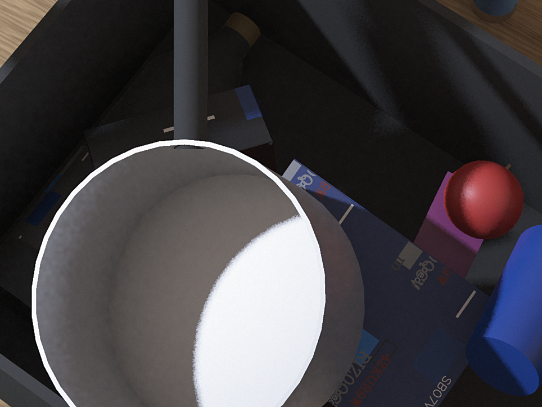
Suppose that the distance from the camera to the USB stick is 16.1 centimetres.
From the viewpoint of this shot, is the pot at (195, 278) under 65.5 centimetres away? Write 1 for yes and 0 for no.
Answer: 0
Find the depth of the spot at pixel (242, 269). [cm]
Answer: It's roughly 102.8 centimetres from the lens.
